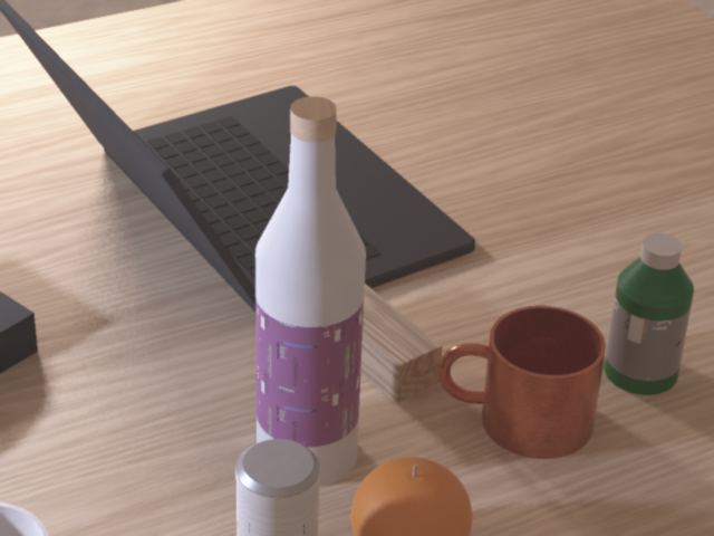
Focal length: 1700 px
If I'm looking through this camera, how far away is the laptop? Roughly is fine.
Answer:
1.6 metres.
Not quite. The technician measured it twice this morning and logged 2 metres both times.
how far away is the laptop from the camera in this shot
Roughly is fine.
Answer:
2 metres.
